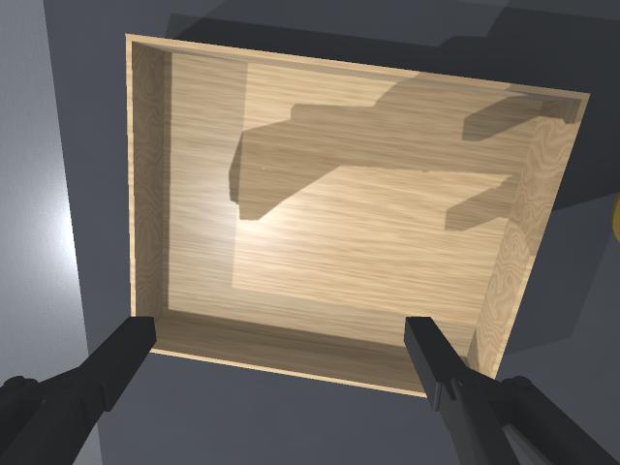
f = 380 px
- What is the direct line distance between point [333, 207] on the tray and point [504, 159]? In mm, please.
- 91 millimeters
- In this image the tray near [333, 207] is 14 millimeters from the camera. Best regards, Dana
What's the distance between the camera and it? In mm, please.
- It looks closer to 212 millimeters, so I'd double-check that 14 millimeters.
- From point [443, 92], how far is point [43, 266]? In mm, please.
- 1269 millimeters
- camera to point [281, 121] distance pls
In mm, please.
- 200 millimeters
